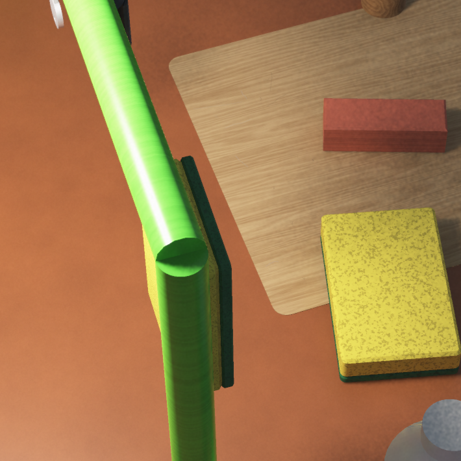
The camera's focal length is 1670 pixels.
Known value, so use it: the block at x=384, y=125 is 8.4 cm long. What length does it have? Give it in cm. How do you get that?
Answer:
Real size = 8.4 cm, as given
There's nothing to calculate: the length is 8.4 cm.
